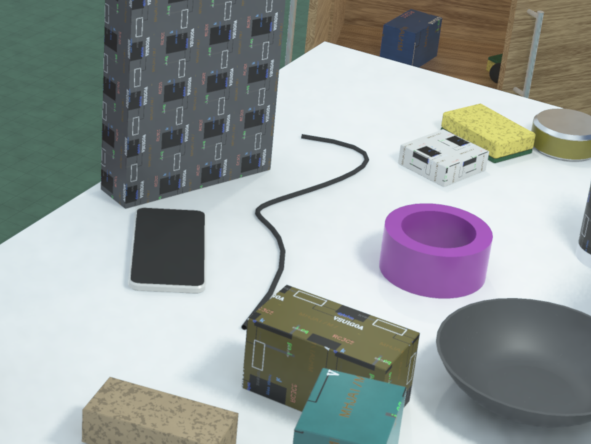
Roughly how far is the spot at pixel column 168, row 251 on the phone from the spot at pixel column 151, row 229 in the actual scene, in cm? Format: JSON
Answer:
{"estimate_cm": 4.7}
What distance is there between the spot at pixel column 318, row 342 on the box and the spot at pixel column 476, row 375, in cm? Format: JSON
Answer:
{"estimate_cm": 17.8}
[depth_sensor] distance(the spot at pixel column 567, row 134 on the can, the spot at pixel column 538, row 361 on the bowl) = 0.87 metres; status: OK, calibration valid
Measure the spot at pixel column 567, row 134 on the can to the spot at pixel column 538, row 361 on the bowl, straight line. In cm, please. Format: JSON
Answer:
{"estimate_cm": 87}
